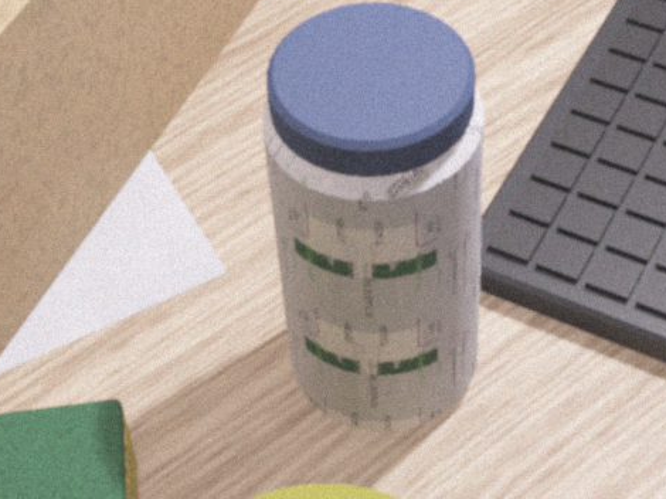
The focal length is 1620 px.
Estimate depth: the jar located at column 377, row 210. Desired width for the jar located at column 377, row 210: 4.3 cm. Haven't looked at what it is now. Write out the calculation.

True span ~ 6.3 cm
Endpoints: (274, 216), (481, 216)
Apparent span = 481 - 274 = 207 px
Distance from the camera = focal length * true span / apparent span = 1620 * 6.3 / 207 = 49.3 cm
